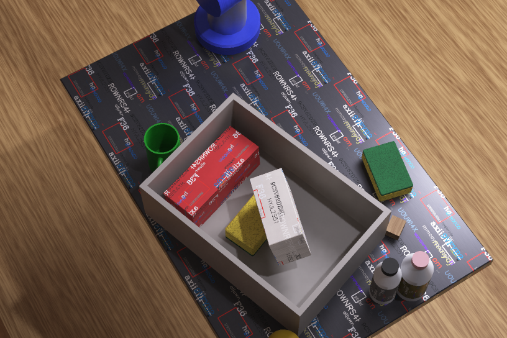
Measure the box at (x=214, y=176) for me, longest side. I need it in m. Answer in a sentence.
It's about 0.19 metres long.

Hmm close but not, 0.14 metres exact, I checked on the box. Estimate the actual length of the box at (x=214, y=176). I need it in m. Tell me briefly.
Based on your figure, 0.14 metres.

